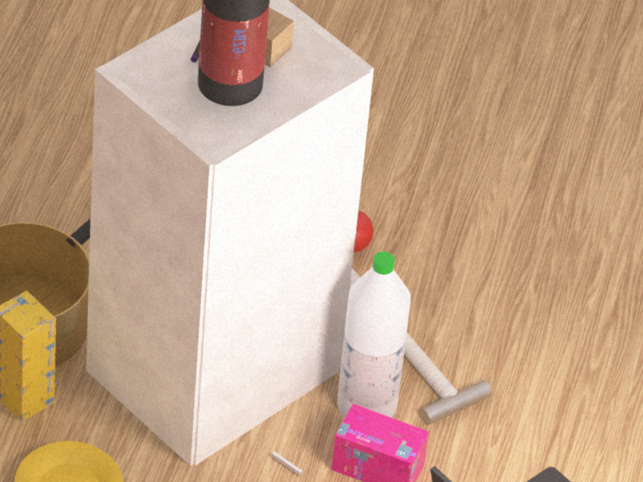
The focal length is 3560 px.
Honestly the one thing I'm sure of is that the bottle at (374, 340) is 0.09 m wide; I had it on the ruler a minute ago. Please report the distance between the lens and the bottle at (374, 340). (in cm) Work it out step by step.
Physical span ≈ 9.0 cm (given)
Edge pixels: (345, 332), (405, 338)
Span in the image = √((405 - 345)² + (338 - 332)²) = 60 px
Distance from the camera = focal length · physical span / span in the image = 3560 · 9.0 / 60 = 534.0 cm
